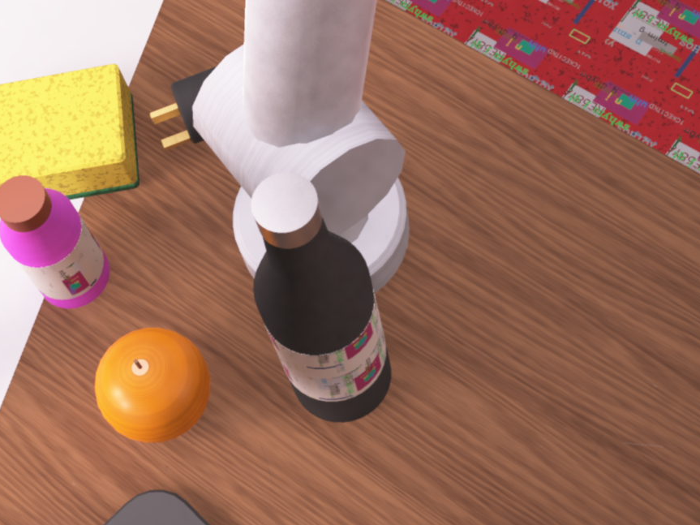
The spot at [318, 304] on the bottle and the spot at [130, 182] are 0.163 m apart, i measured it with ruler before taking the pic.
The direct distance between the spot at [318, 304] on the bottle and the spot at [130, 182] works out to 0.163 m.
